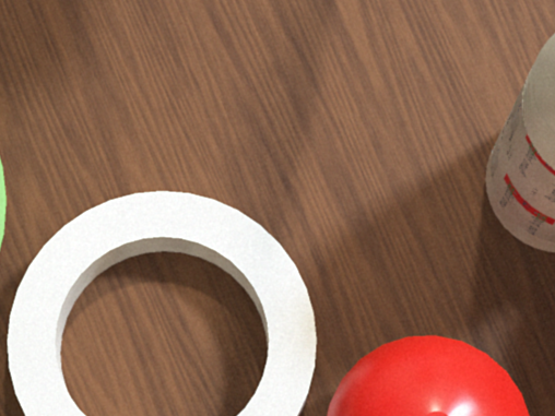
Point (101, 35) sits 75.4 cm from the camera.
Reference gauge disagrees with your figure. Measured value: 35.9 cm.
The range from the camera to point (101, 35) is 35.9 cm.
